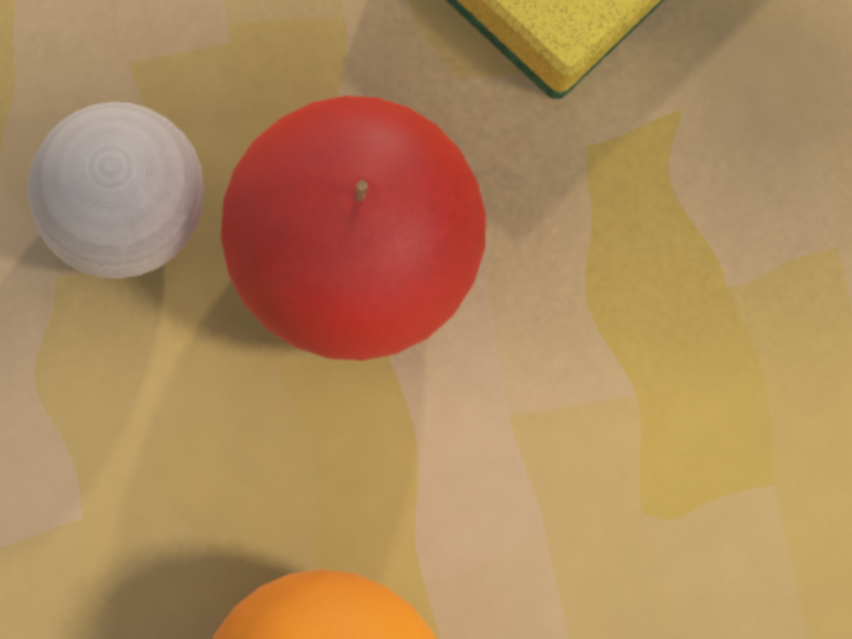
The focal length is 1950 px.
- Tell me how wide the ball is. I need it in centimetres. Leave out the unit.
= 4.6
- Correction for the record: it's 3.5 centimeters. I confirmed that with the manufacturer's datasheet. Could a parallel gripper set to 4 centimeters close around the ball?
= yep
